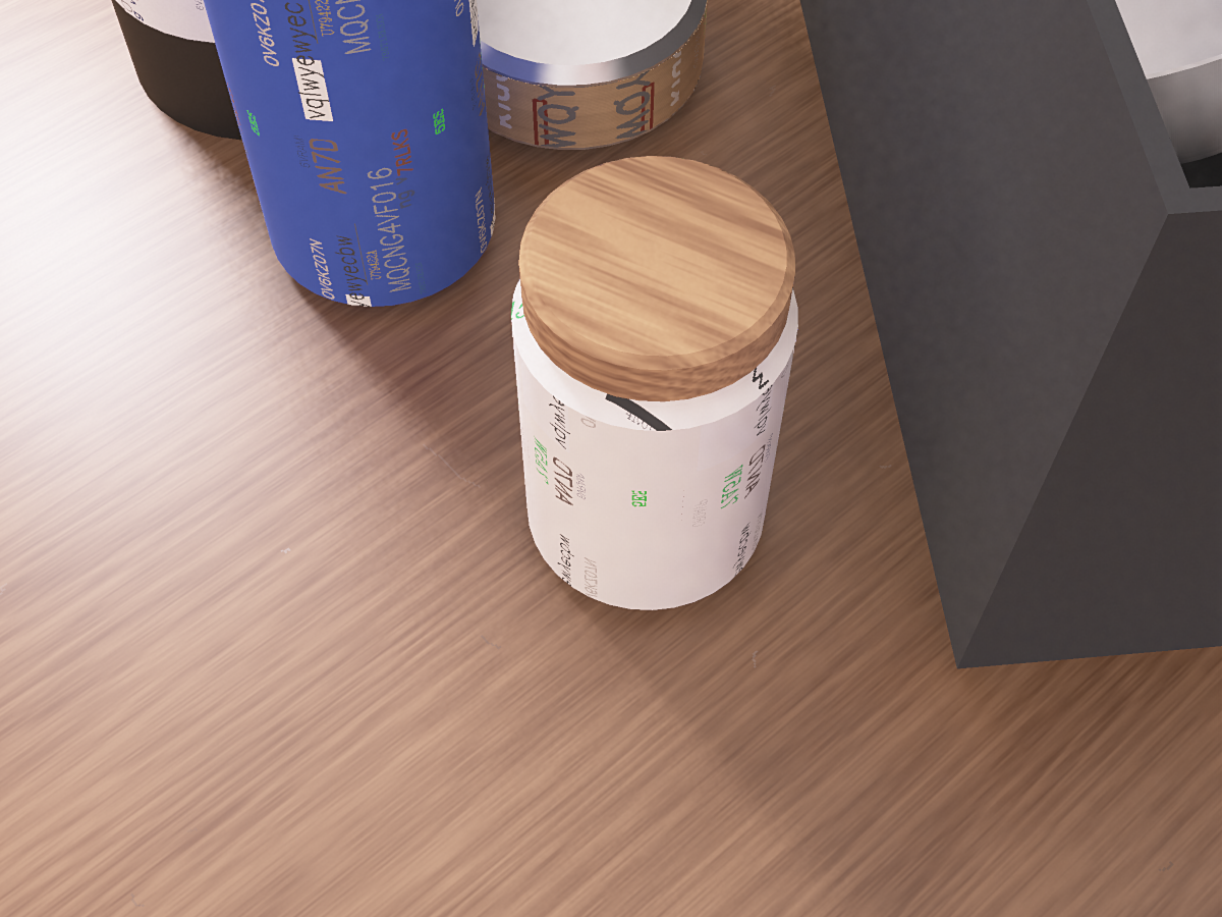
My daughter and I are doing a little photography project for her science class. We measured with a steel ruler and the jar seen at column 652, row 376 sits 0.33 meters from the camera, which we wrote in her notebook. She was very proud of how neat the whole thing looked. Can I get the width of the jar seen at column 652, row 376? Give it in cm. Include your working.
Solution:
Depth = 33.0 cm (as stated)
Edge pixels: (518, 389), (788, 376)
Size in pixels = √((788 − 518)² + (389 − 376)²) = 270 px
Focal length ≈ 1530 px
Actual size = depth × size in pixels / focal length = 33.0 × 270 / 1530 = 5.8 cm
